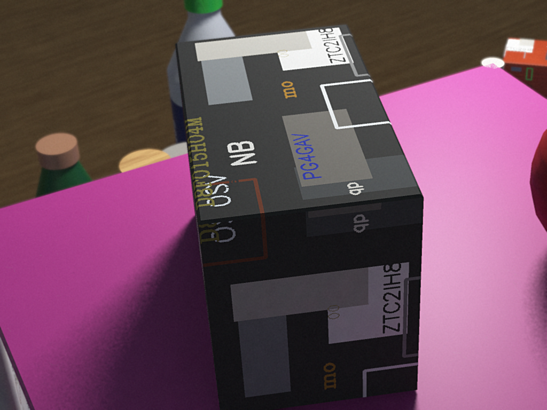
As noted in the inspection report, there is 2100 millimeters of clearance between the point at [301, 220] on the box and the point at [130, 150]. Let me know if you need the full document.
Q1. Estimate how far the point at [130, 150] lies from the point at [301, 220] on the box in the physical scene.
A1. 2100 millimeters

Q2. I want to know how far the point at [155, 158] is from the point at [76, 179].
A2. 186 millimeters

